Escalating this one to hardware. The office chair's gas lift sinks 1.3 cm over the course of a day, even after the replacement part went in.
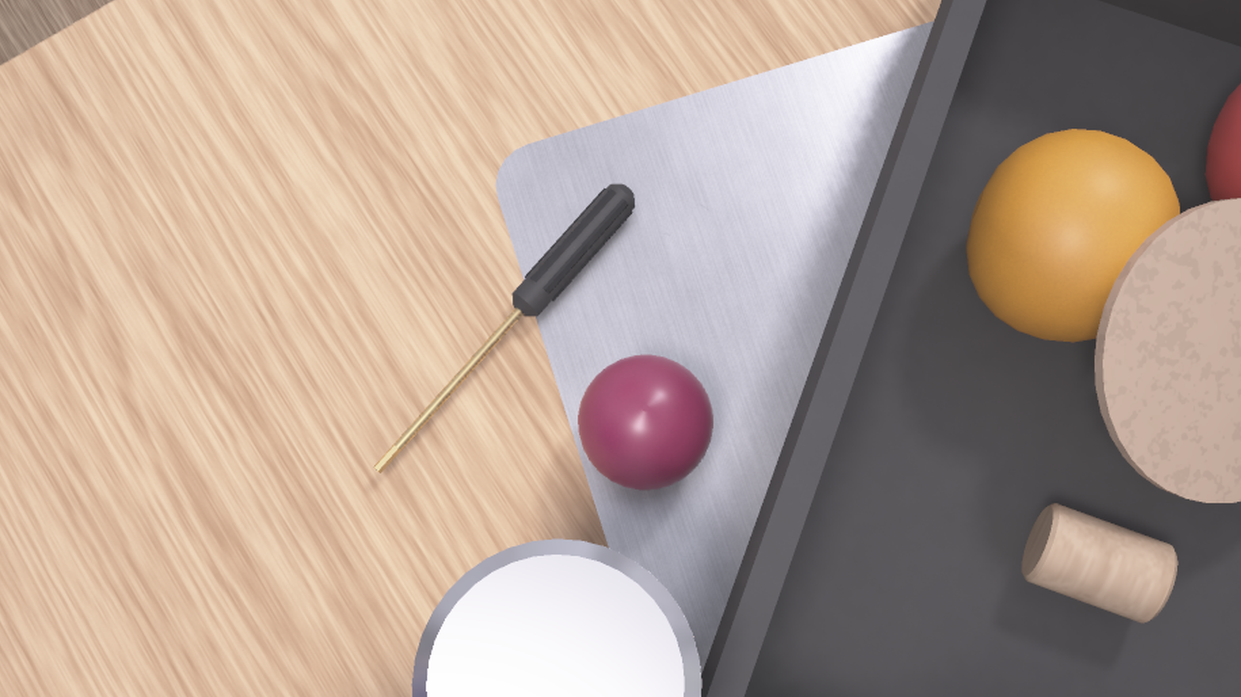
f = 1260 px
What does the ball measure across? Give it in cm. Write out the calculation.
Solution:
Distance from the camera: about 38.4 cm
Opposite edges: (578, 422), (712, 422)
Span in pixels = 712 - 578 = 134 px
True span = distance from the camera * span in pixels / focal length = 38.4 * 134 / 1260 = 4.1 cm
